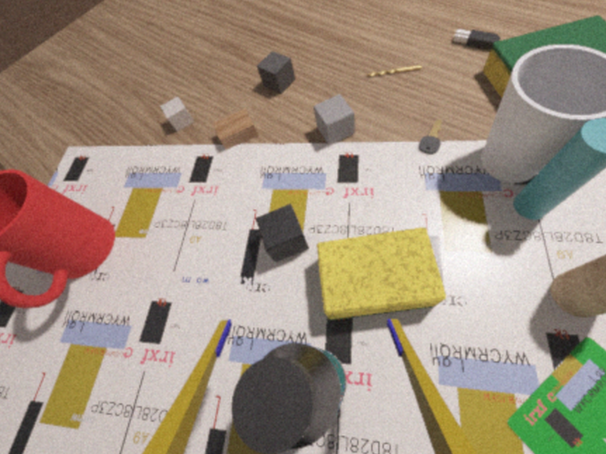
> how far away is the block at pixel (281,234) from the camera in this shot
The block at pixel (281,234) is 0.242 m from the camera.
It's 0.242 m away.
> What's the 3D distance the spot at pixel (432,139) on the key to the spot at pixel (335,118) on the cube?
It comes to 0.098 m.
